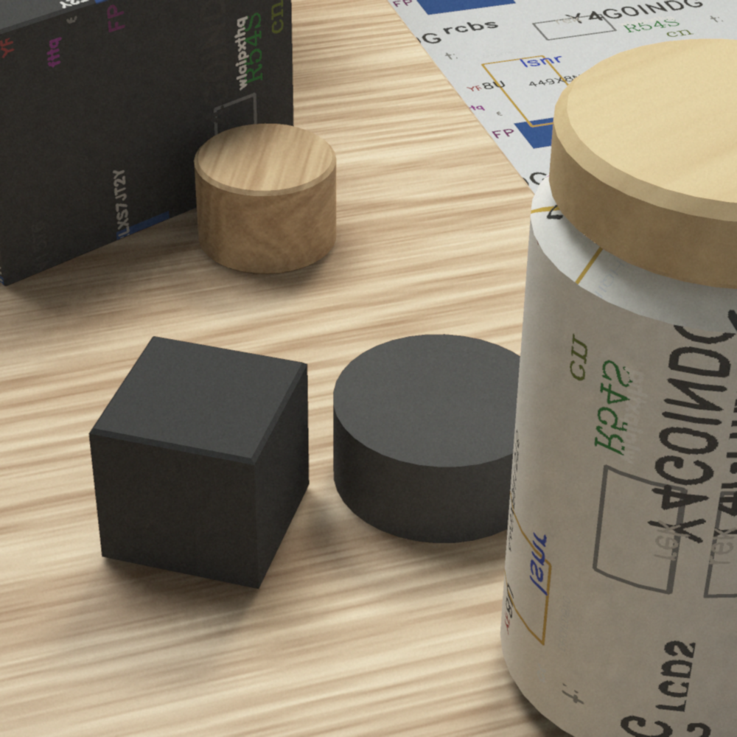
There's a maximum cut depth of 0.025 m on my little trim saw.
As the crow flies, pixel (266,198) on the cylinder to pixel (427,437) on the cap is 0.101 m.
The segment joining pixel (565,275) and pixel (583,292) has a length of 0.005 m.
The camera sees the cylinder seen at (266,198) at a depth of 0.454 m.
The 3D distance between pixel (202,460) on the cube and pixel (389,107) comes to 0.214 m.
